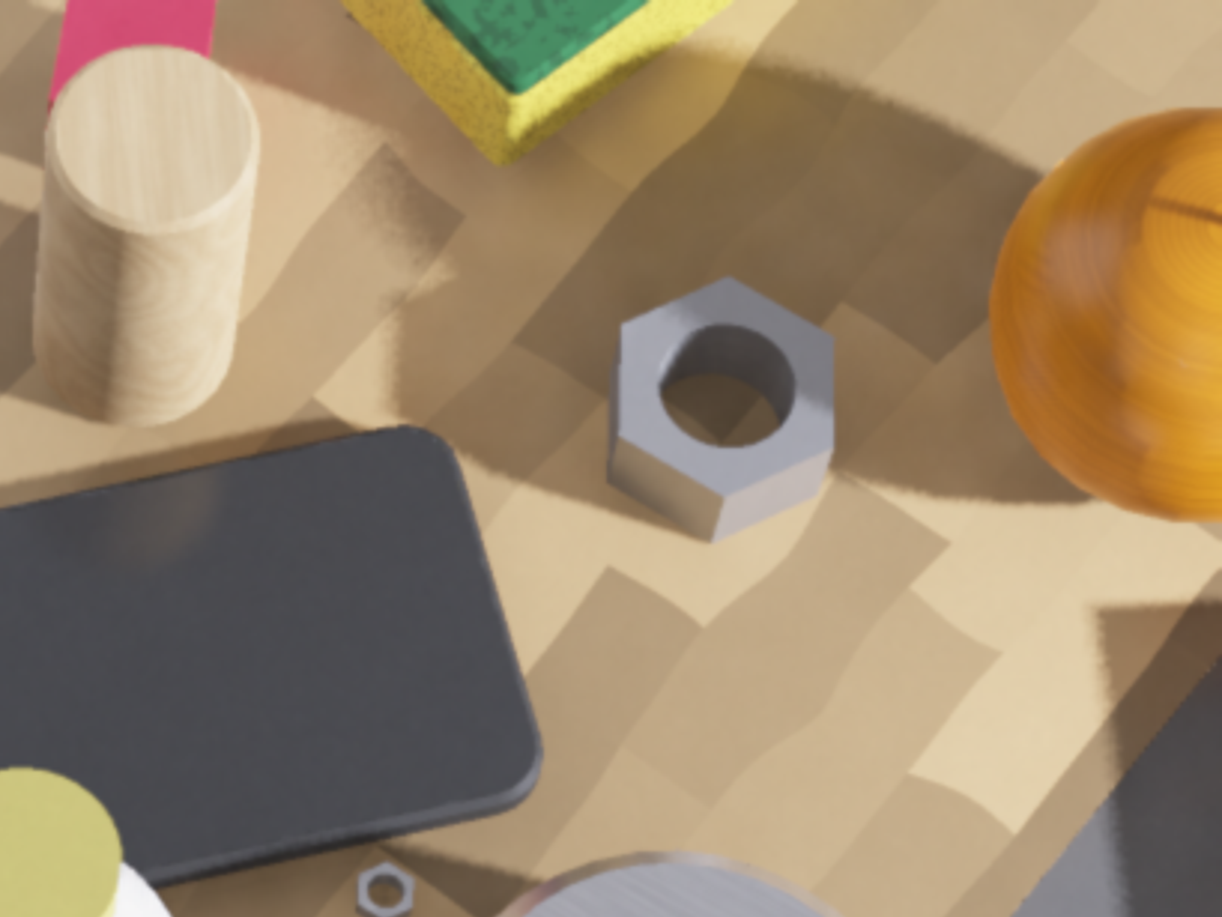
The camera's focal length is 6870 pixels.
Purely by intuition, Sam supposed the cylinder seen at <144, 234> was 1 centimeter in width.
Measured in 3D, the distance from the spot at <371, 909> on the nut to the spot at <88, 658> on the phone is 7 centimeters.
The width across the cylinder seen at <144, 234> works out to 4 centimeters.
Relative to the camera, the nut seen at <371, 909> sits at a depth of 122 centimeters.
